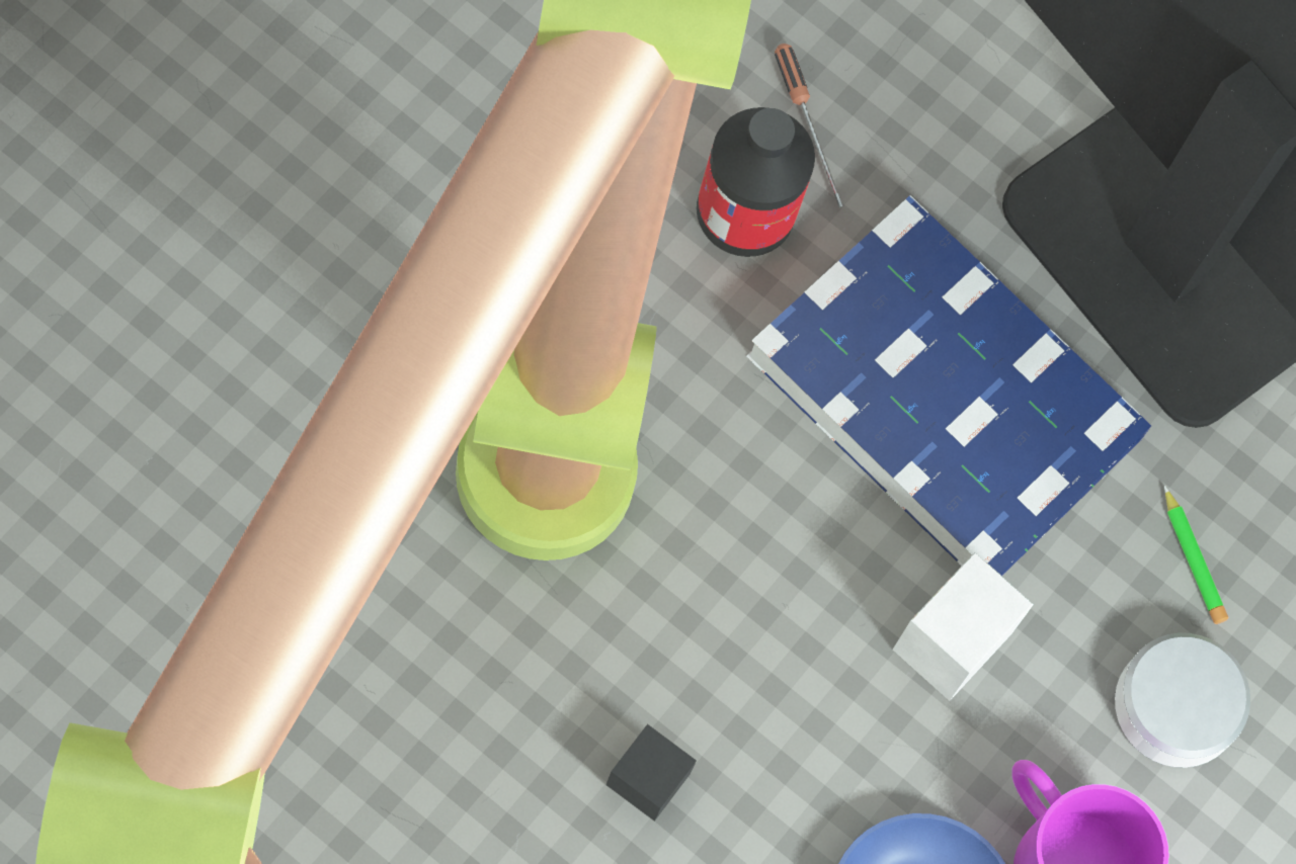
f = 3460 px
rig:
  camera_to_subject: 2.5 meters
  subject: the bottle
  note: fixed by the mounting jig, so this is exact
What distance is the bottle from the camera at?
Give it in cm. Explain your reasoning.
Distance from the camera ≈ 250.0 cm (from the question)
No estimate is needed, so the answer is 250.0 cm.
